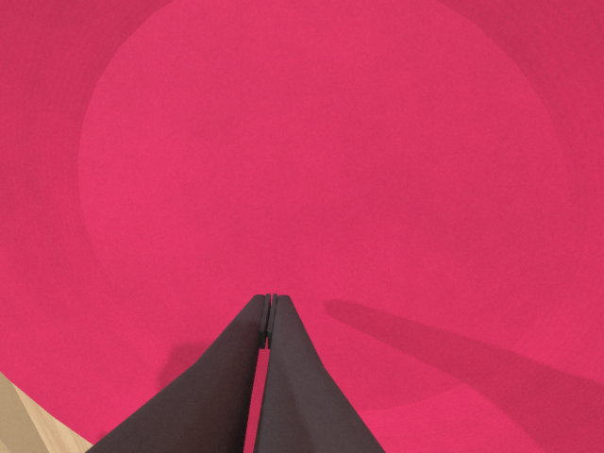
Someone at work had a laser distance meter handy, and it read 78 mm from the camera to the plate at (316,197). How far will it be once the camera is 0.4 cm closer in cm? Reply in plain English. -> It works out to 7.4 cm.
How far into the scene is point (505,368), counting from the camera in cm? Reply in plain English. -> 8.9 cm.
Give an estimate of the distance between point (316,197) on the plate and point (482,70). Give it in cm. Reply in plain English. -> It comes to 3.9 cm.
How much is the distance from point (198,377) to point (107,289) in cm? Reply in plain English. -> Straight line: 6.7 cm.
